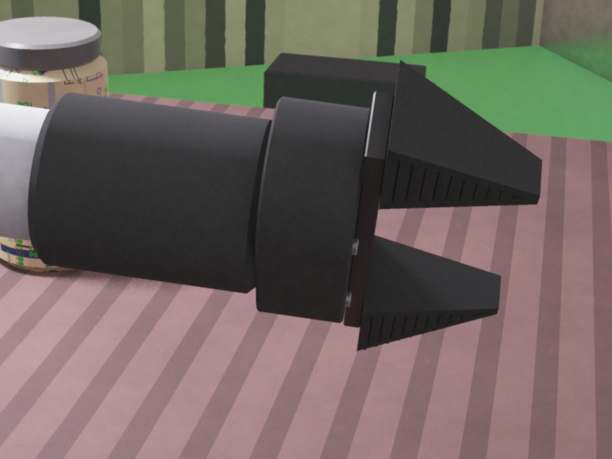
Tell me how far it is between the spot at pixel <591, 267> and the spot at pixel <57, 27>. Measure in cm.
35.7
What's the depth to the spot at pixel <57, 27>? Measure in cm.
71.1
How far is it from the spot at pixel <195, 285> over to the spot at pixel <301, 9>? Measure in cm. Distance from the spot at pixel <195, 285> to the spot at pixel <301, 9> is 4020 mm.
402
